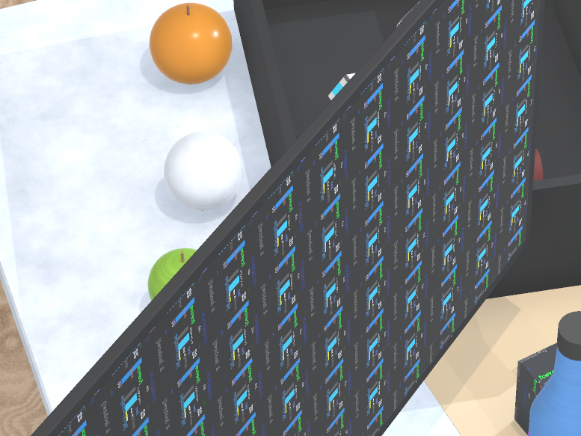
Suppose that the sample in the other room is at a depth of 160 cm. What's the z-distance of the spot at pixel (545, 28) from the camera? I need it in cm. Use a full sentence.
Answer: The range from the camera to the spot at pixel (545, 28) is 212 cm.
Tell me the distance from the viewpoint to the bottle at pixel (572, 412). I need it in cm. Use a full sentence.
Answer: Relative to the camera, the bottle at pixel (572, 412) sits at a depth of 160 cm.
